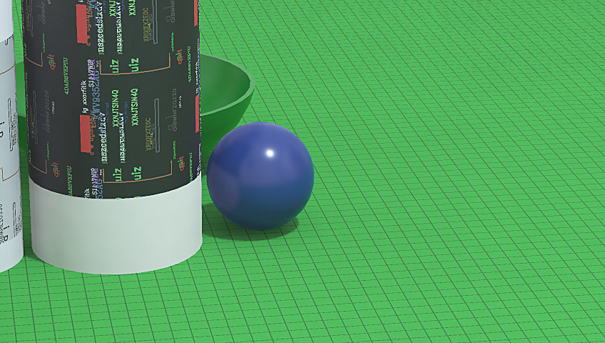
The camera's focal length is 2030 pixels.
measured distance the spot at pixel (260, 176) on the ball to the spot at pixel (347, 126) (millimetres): 206
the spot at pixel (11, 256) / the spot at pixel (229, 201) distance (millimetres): 115
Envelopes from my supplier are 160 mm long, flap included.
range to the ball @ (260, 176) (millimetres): 1036
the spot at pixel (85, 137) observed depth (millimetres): 988
